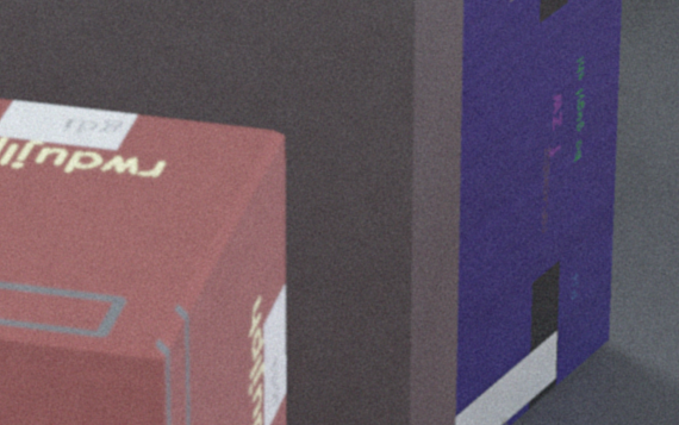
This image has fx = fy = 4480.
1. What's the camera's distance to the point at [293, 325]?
44.3 centimeters, roughly.
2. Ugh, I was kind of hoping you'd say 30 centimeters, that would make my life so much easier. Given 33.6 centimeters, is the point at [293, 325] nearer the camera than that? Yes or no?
No
